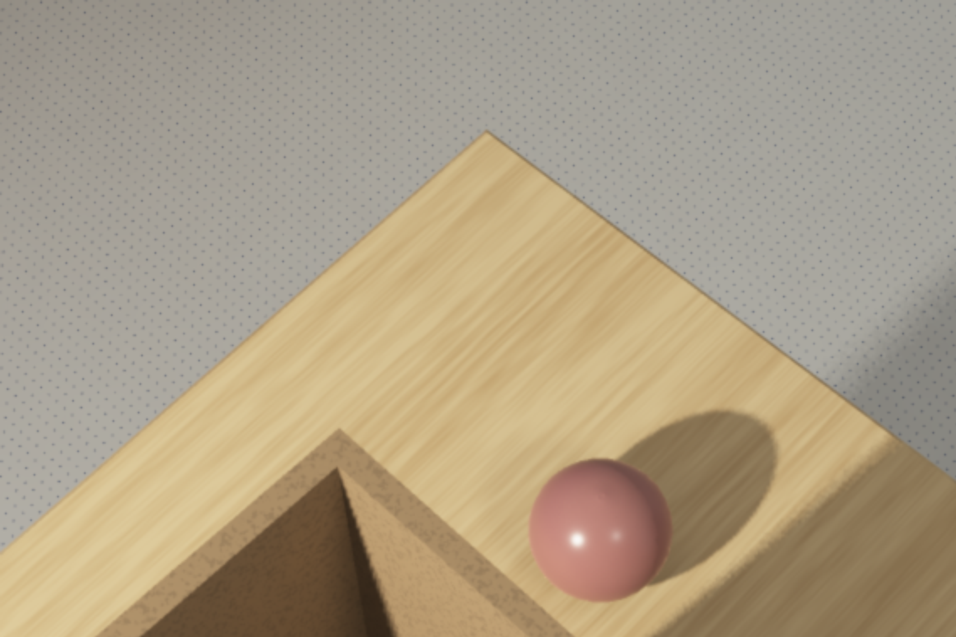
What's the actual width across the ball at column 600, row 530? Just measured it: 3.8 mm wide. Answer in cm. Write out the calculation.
3.8 mm can't be right, so I'll go by the picture.
Distance from the camera ≈ 63.3 cm
Opposite edges: (530, 530), (671, 530)
Size in the image = 671 - 530 = 141 px
Focal length ≈ 2330 px
Physical size = distance from the camera * size in the image / focal length = 63.3 * 141 / 2330 = 3.8 cm
